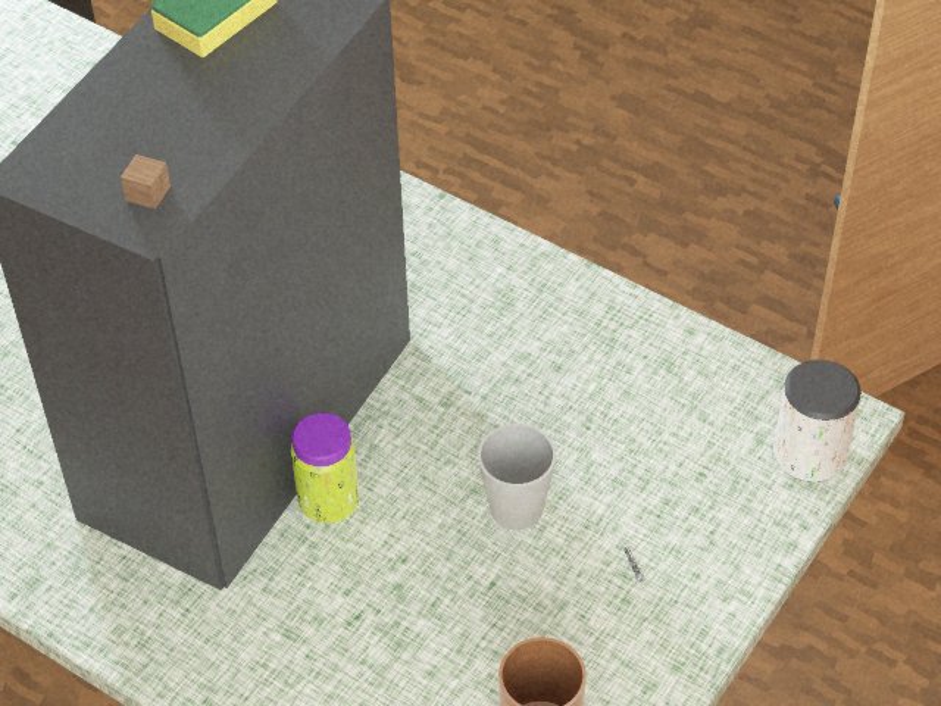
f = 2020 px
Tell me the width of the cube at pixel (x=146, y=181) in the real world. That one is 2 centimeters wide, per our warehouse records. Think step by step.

True span = 2.0 cm (given)
Answer: 2.0 cm
